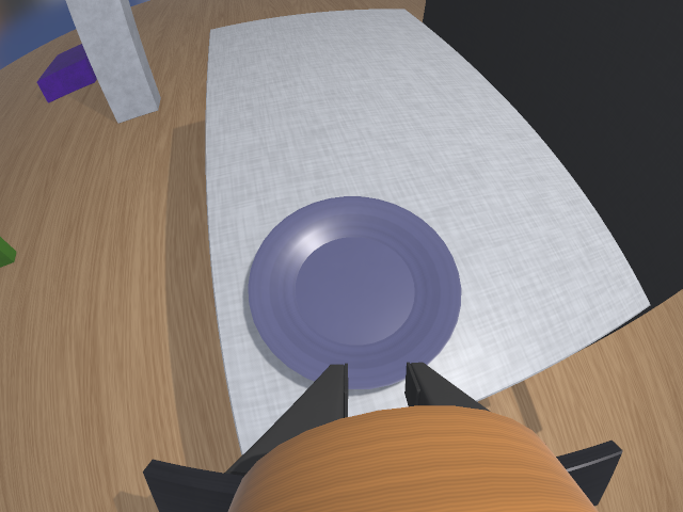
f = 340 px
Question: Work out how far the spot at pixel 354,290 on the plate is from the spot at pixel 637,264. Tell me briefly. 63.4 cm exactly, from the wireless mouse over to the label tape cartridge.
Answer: roughly 52 cm

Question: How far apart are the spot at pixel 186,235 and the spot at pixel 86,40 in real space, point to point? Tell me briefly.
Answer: Estimated: 113 cm.

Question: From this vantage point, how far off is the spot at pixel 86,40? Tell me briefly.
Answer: It's about 106.4 cm away.

